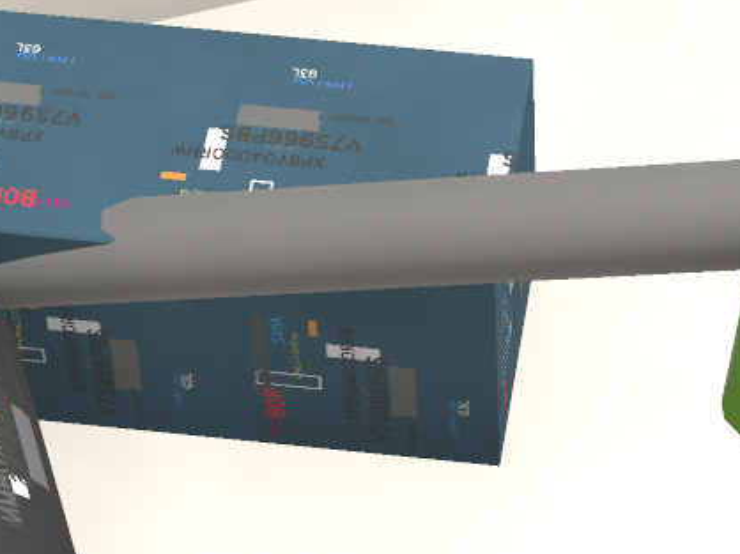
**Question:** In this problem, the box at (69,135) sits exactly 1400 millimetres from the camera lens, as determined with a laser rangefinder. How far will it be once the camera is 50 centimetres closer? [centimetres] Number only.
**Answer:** 90

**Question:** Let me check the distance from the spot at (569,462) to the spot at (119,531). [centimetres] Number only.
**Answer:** 15

